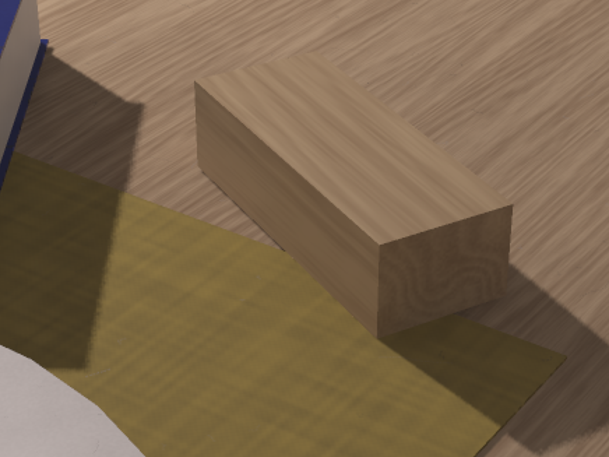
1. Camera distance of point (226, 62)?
49.6 cm
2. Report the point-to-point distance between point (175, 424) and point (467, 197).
8.4 cm
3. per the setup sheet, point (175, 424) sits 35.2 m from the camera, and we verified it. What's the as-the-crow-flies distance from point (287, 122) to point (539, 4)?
15 cm
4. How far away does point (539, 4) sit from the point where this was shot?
53.2 cm
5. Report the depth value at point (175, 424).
That 35.2 m doesn't fit this picture. I'd estimate 35.2 cm.
